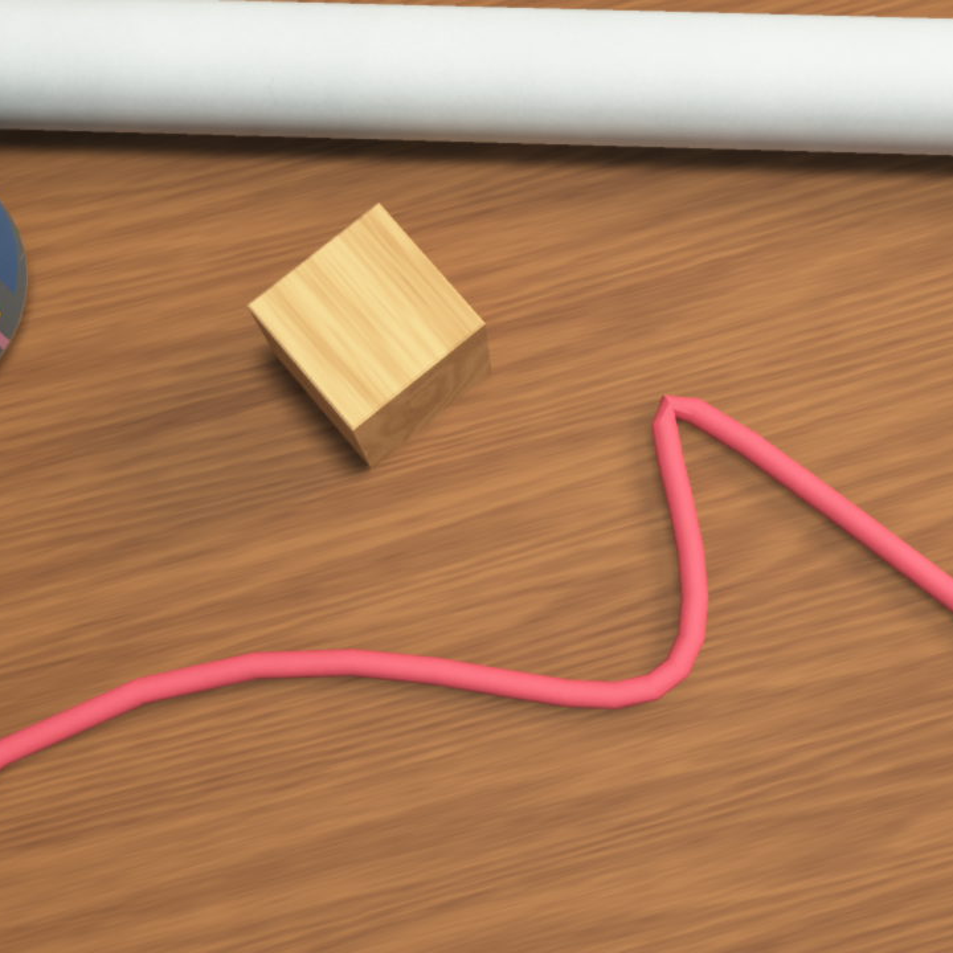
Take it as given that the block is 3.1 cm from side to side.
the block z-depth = 25.9 cm.
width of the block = 3.1 cm.
